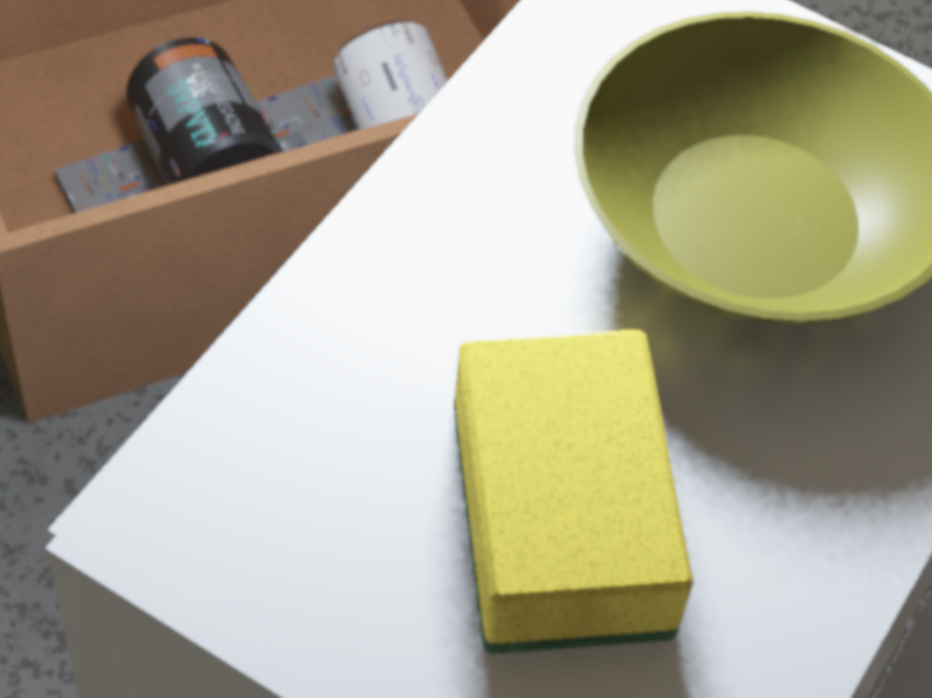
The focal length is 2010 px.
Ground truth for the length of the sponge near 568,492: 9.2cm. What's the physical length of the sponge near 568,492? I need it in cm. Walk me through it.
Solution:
True size = 9.2 cm (your figure)
So the length is 9.2 cm.
